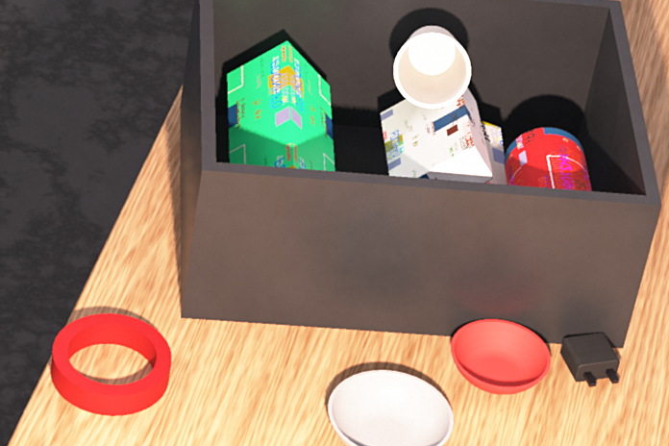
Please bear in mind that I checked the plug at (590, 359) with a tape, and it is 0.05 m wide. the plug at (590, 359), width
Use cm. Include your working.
Actual size ≈ 5.0 cm (as stated)
Answer: 5.0 cm
